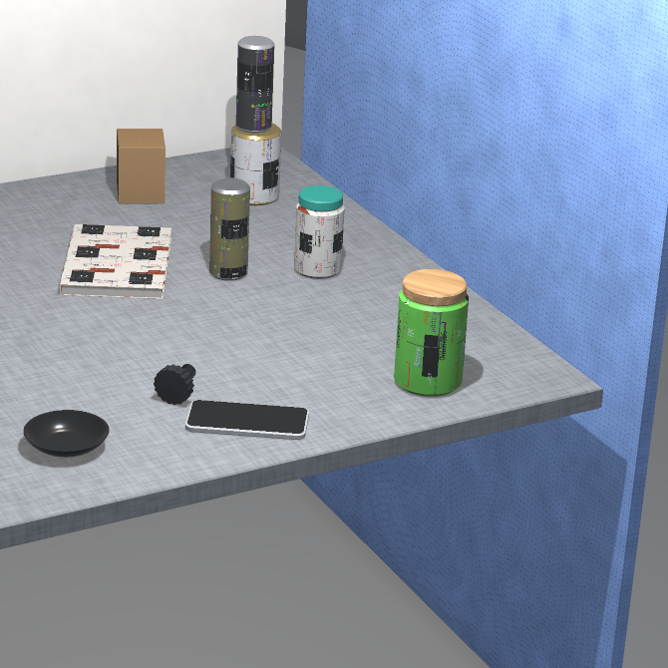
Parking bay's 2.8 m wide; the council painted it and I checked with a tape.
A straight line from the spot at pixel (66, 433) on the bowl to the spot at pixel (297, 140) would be 2.66 m long.
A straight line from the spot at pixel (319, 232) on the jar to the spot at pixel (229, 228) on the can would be 0.12 m long.
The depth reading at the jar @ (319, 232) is 2.99 m.
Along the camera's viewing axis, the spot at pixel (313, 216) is 2.98 m out.
